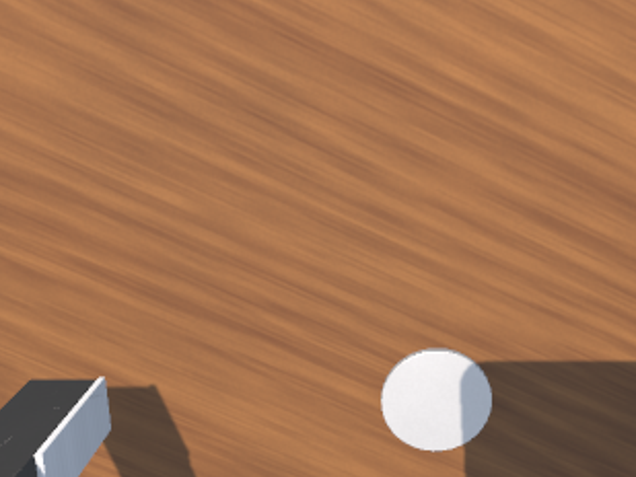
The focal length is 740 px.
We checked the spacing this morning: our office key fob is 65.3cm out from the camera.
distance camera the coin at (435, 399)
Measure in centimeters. ~15.9cm
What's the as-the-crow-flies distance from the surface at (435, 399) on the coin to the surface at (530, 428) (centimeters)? ~2.3cm
